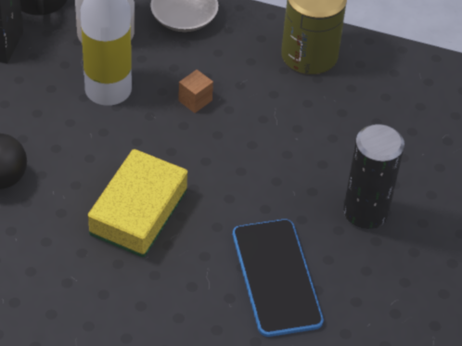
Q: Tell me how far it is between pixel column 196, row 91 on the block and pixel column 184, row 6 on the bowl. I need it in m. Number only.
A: 0.19
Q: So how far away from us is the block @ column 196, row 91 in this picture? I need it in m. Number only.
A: 1.64
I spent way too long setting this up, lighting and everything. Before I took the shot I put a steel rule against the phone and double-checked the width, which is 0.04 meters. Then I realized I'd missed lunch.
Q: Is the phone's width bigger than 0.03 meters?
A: yes
